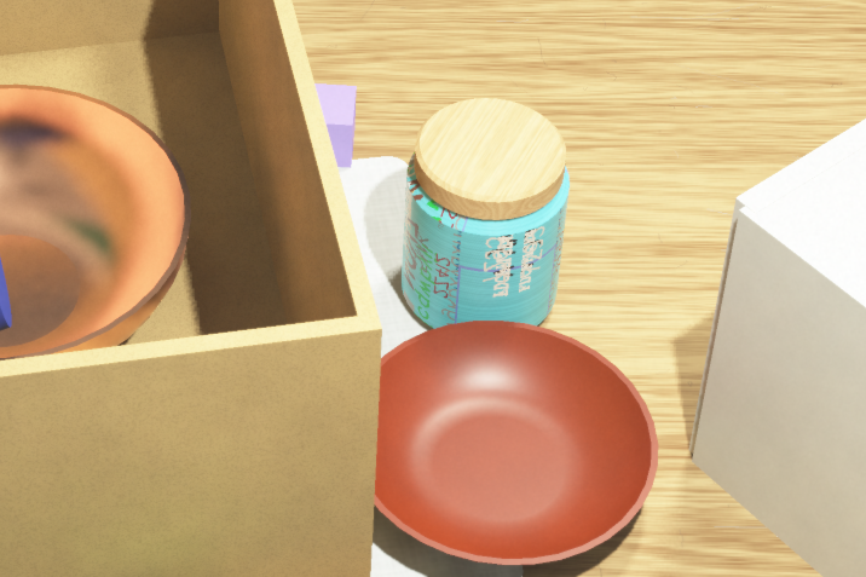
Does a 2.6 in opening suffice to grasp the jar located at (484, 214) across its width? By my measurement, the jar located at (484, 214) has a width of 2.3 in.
yep
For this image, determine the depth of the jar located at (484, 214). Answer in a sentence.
It's 31.9 in away.
